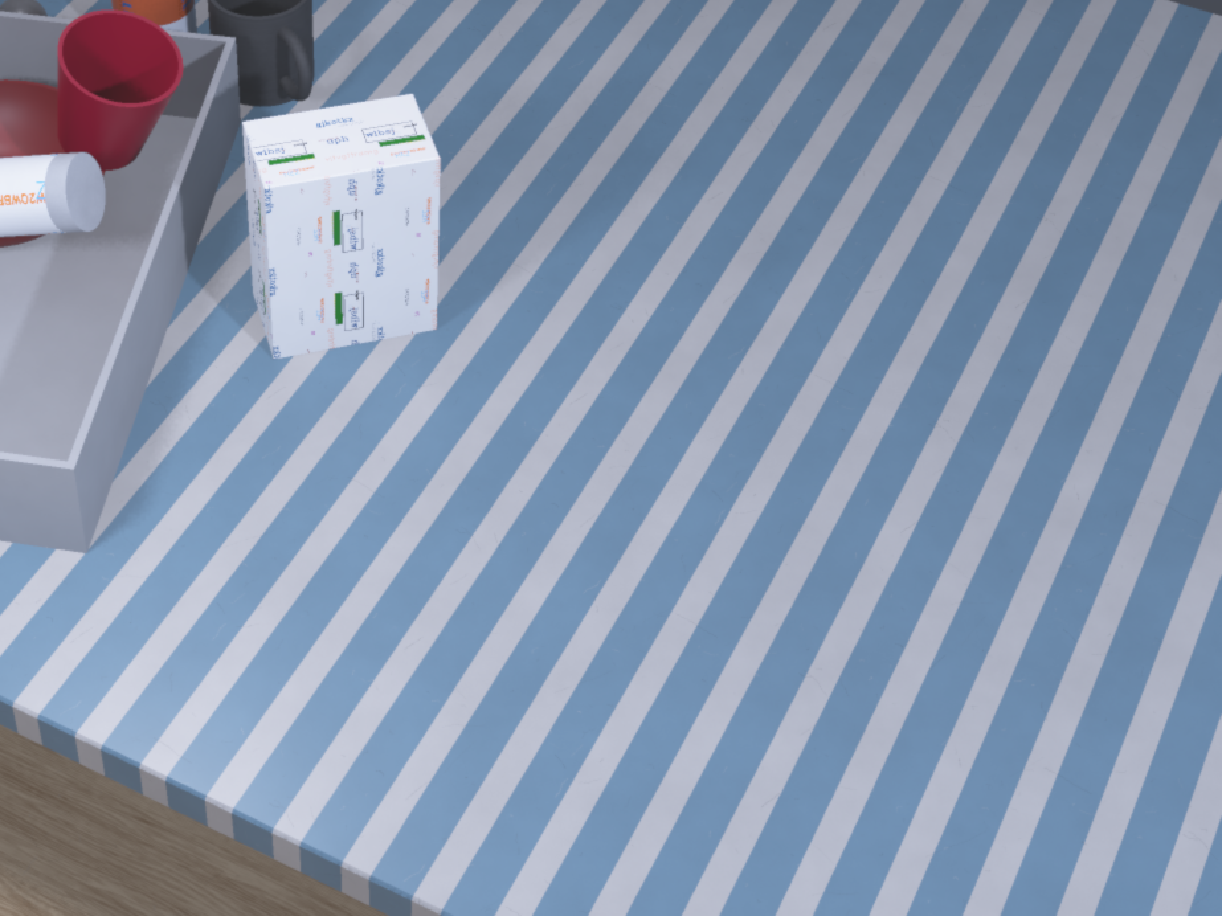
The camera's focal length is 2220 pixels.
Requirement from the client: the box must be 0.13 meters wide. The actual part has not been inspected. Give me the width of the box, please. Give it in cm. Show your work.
Depth: about 136.6 cm
Edges: (250, 241), (438, 210)
Apparent span = sqrt((438 - 250)^2 + (241 - 210)^2) = 191 px
Physical span = depth * apparent span / focal length = 136.6 * 191 / 2220 = 11.8 cm
